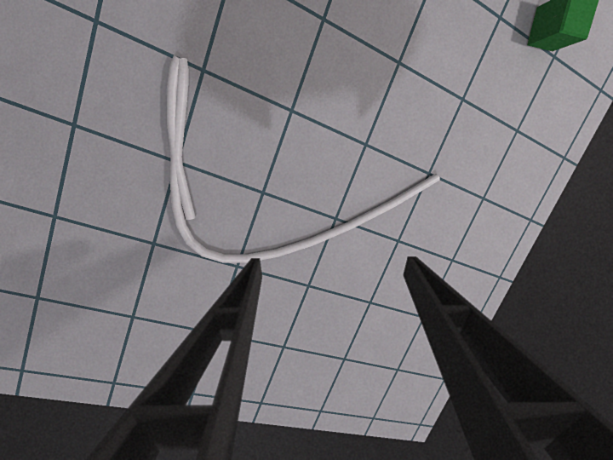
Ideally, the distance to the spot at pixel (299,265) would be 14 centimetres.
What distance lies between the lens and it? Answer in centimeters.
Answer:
The camera is 21.1 centimetres from the spot at pixel (299,265).
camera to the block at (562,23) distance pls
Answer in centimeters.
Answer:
17.9 centimetres.
